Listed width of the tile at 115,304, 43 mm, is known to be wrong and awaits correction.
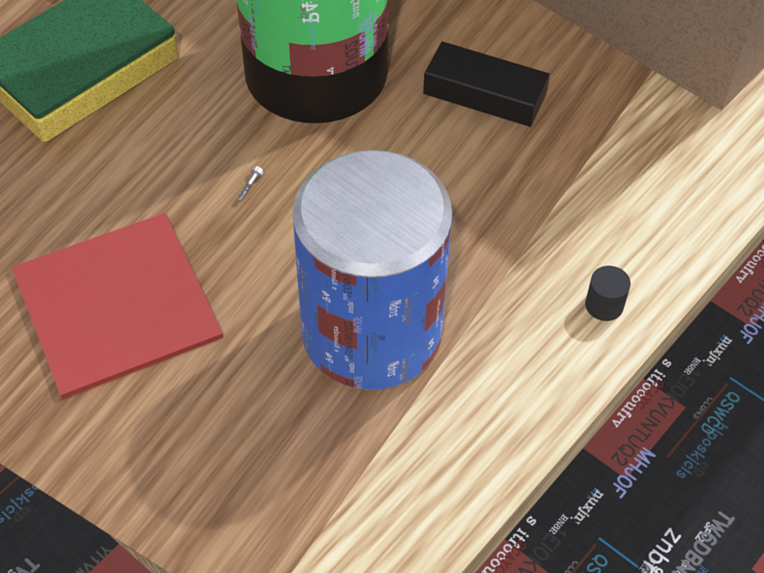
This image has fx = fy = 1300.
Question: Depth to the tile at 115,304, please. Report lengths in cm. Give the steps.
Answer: Actual span ≈ 8.8 cm
Endpoints: (37, 332), (193, 273)
Apparent span = √((193 − 37)² + (332 − 273)²) = 167 px
Depth = focal length × actual span ÷ apparent span = 1300 × 8.8 ÷ 167 = 68.5 cm
